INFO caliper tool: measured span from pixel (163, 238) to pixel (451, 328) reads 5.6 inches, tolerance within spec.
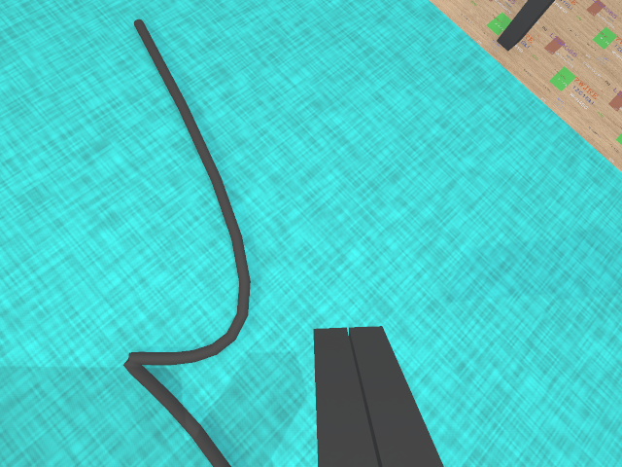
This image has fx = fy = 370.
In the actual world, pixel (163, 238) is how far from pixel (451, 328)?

5.6 inches

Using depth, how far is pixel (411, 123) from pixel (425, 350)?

I get 4.8 inches.

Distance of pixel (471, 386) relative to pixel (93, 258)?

I get 7.1 inches.

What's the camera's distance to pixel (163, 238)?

6.8 inches.

